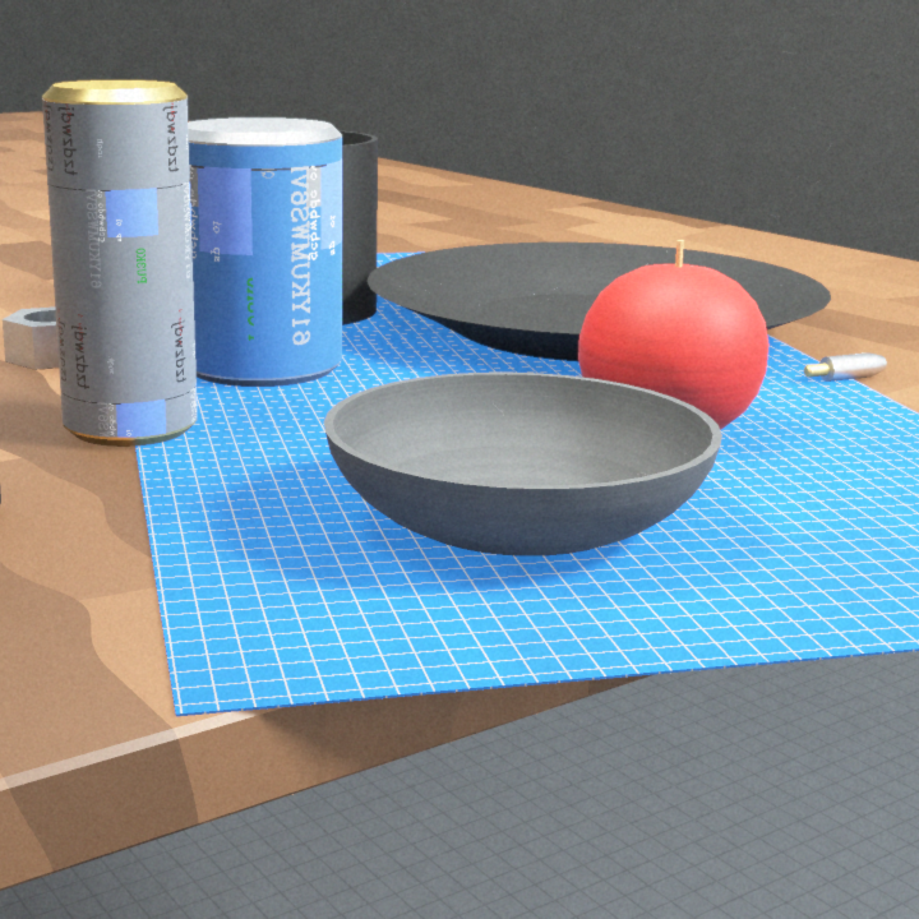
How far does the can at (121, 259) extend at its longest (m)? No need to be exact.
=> It comes to about 0.14 metres.
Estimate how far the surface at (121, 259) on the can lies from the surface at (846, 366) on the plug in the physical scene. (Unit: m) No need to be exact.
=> Approximately 0.33 metres.
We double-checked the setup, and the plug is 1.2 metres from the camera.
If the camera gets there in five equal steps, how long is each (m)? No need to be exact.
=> Going by the figure you gave, it's 0.24 metres.
